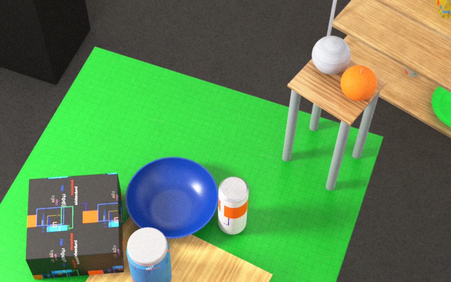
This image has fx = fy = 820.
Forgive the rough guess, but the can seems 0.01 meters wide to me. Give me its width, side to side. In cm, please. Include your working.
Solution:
Distance from the camera ≈ 145.6 cm
Endpoints: (218, 205), (247, 205)
Apparent span = 247 - 218 = 29 px
Physical span = distance from the camera * apparent span / focal length = 145.6 * 29 / 820 = 5.1 cm
